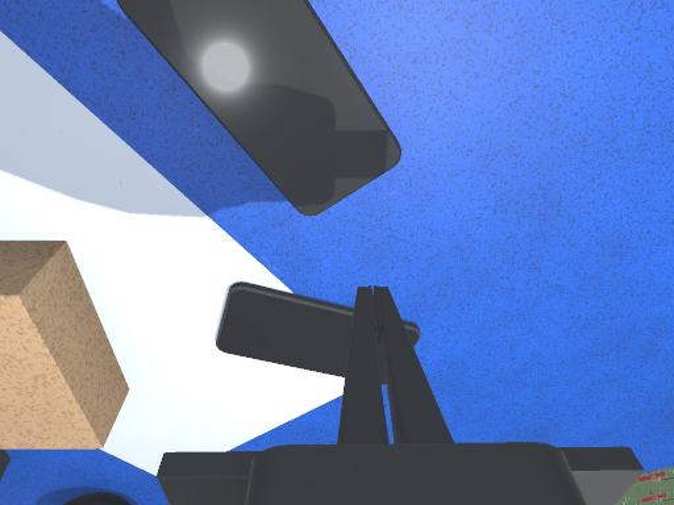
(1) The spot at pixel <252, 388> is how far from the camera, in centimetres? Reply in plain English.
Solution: I'd say 38 cm.
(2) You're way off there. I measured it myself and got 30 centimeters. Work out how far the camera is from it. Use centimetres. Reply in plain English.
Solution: Using the given value, 30 cm.
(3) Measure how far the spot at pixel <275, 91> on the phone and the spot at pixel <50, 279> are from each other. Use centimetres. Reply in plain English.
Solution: It comes to 14.7 cm.
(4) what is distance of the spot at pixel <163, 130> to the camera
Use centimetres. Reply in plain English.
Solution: 19.1 cm.
